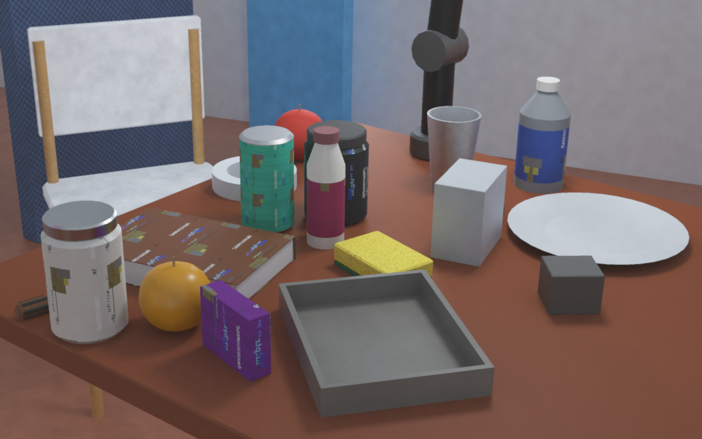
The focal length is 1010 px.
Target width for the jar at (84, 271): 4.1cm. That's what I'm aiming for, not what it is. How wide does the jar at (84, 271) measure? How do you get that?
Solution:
Distance from the camera ≈ 97.9 cm
Edges: (45, 276), (124, 267)
Span in pixels = √((124 − 45)² + (276 − 267)²) = 80 px
True span = distance from the camera × span in pixels ÷ focal length = 97.9 × 80 ÷ 1010 = 7.8 cm
